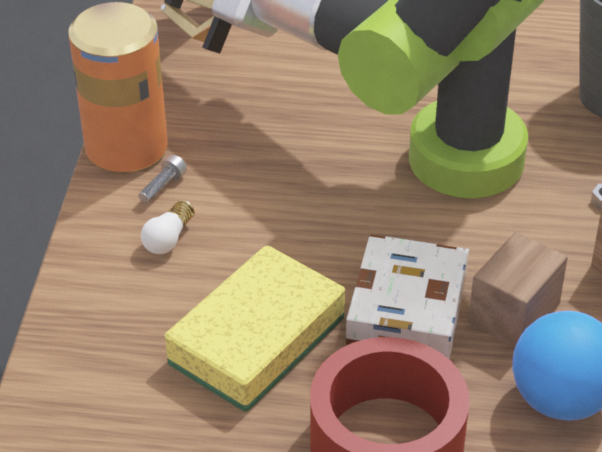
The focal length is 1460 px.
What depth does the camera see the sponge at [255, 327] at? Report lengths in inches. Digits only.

39.1

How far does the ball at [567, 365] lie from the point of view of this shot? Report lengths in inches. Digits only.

36.5

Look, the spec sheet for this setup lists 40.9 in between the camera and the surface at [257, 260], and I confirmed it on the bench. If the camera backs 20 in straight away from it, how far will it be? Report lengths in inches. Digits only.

60.9

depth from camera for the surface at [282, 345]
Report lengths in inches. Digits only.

38.6

